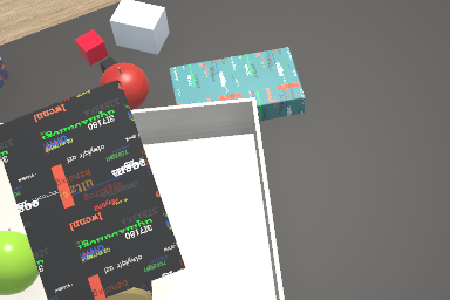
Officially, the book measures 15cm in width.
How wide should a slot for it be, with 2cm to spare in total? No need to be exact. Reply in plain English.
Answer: That comes to 17cm.
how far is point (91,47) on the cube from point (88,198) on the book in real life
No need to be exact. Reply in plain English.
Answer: 33cm
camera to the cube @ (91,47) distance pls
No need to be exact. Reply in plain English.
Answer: The camera is 103cm from the cube @ (91,47).
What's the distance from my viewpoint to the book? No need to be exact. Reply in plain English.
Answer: It's 79cm away.
